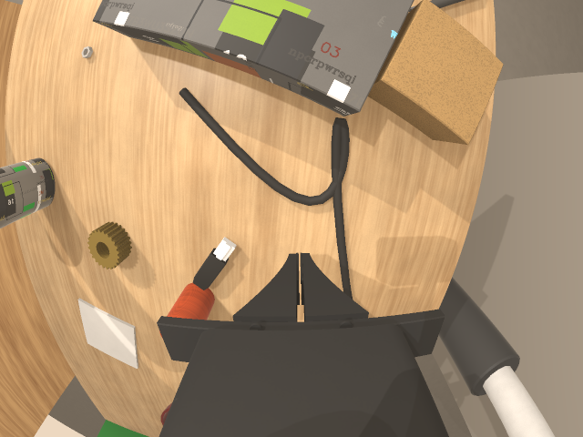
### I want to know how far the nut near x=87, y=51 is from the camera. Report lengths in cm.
14.9cm

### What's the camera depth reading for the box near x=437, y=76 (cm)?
11.9cm

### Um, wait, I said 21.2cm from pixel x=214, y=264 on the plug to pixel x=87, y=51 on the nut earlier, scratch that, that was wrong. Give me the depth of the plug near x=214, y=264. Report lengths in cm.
20.1cm

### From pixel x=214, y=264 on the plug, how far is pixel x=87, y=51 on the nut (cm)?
22.1cm

